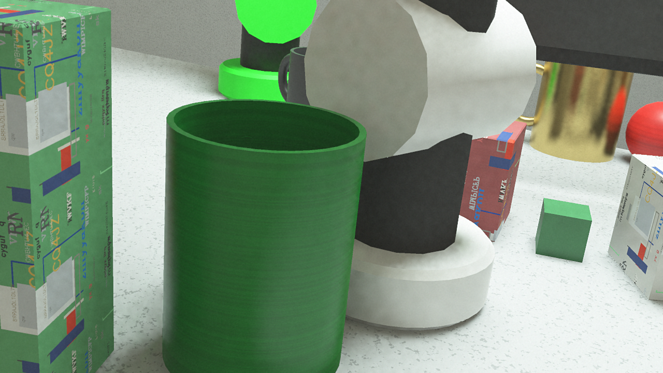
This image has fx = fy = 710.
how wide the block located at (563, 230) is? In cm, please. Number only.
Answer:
3.3
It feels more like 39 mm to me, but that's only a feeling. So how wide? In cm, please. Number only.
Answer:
3.3
